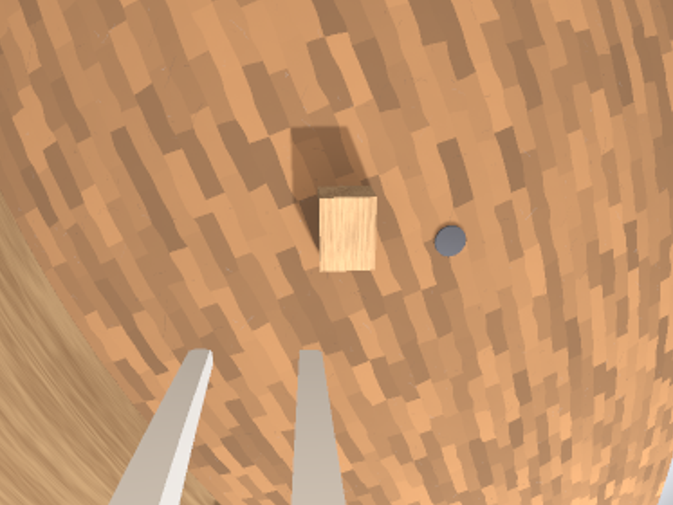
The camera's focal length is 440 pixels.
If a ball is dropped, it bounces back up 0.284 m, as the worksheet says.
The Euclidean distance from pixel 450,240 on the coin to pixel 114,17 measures 0.284 m.
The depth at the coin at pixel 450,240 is 0.314 m.
